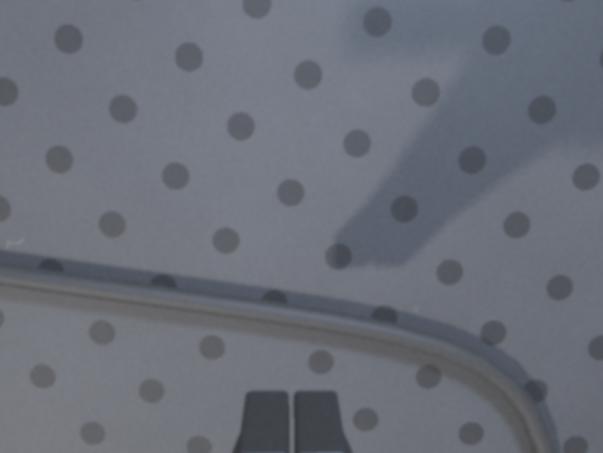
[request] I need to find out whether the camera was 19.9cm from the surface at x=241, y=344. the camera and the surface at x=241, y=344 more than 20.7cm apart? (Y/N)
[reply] N
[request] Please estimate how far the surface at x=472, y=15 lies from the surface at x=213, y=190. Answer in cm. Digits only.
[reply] 8.1
